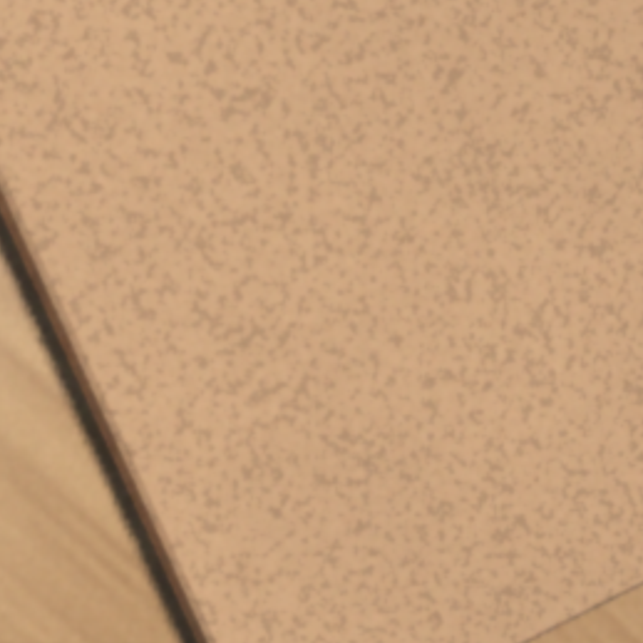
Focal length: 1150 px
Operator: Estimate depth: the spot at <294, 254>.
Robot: About 4.9 in from the camera.
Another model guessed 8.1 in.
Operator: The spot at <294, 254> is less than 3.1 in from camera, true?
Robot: no
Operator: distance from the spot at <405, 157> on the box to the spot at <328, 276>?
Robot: Straight line: 0.6 in.
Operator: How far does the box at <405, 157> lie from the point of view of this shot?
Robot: I'd estimate 5 in.
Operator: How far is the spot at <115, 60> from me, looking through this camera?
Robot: The depth is 4.7 in.
